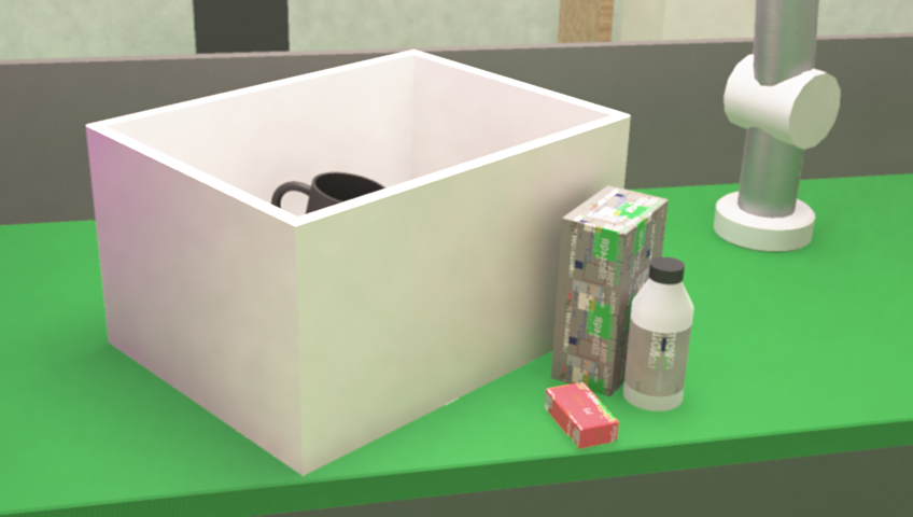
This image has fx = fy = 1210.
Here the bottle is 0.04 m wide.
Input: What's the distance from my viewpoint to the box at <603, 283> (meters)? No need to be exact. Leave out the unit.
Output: 0.8
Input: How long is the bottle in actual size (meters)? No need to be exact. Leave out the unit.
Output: 0.1
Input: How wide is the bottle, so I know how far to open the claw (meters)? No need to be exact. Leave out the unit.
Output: 0.04
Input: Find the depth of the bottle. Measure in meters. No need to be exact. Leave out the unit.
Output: 0.79
